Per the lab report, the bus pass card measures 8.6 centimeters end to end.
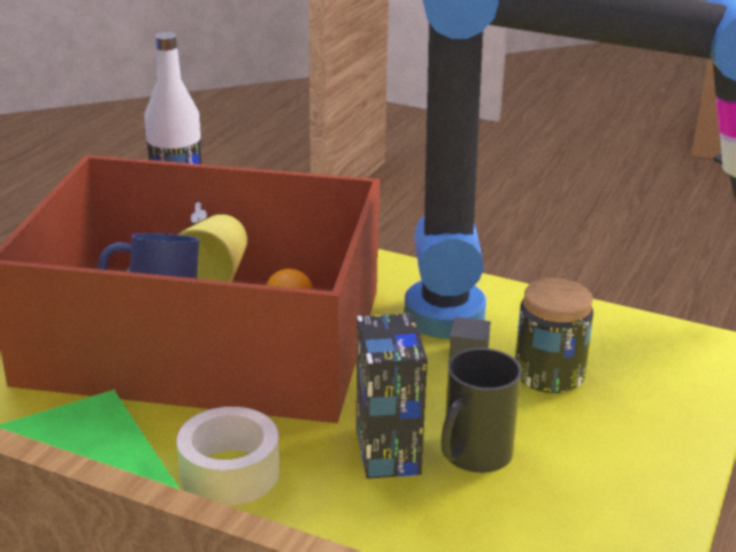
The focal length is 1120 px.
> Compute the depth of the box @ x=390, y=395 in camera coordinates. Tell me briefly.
It's about 114.2 centimeters away.
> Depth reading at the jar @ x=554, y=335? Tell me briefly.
That's 128.8 centimeters.
